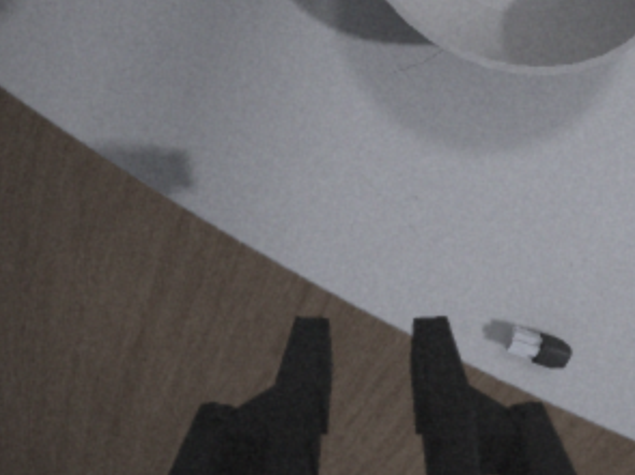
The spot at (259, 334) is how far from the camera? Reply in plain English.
Relative to the camera, the spot at (259, 334) sits at a depth of 39.4 inches.
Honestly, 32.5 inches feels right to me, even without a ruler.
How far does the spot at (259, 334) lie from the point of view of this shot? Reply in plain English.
Seen from the camera, the spot at (259, 334) lies at a depth of 39.4 inches.
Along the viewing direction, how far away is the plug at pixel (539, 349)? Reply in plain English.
Relative to the camera, the plug at pixel (539, 349) sits at a depth of 8.1 inches.
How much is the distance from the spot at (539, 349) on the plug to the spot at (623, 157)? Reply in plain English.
As the crow flies, the spot at (539, 349) on the plug to the spot at (623, 157) is 3.9 inches.
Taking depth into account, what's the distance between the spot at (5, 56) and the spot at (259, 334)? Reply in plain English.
A string stretched from the spot at (5, 56) to the spot at (259, 334) would measure 32.2 inches.
